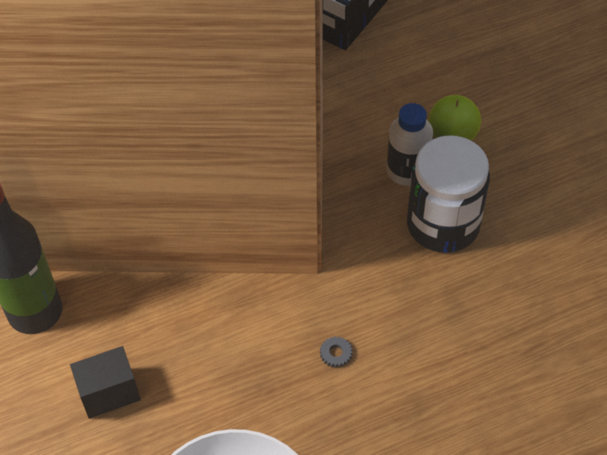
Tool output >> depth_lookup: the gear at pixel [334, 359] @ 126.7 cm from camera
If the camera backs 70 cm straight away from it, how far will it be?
196.7 cm.

